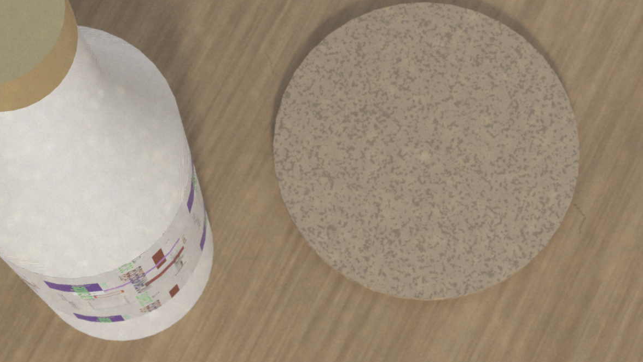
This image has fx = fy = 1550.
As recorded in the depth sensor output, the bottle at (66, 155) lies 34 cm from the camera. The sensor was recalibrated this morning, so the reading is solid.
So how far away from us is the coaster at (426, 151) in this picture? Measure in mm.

About 521 millimetres

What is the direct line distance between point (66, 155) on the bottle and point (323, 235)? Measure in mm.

About 185 millimetres

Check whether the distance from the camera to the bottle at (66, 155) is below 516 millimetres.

Yep

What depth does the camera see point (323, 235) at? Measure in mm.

About 514 millimetres

